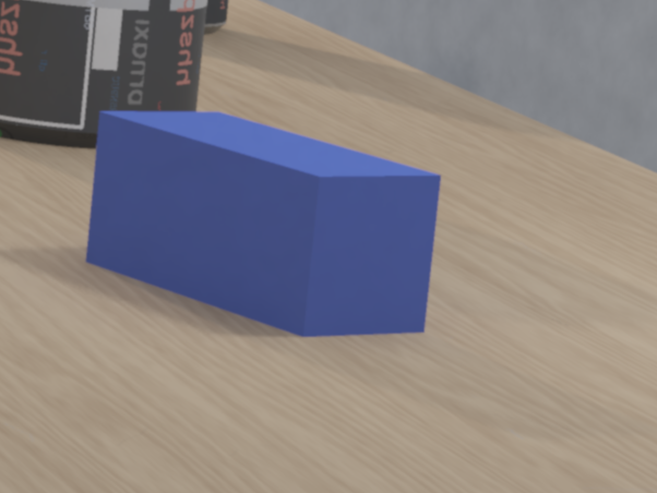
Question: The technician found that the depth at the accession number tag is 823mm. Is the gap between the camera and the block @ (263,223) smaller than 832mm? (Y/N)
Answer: N.

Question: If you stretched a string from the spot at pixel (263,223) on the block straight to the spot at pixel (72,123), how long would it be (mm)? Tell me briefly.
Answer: They're about 277mm apart.

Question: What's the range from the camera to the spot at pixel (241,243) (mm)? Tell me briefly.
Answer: Somewhere near 1136mm.

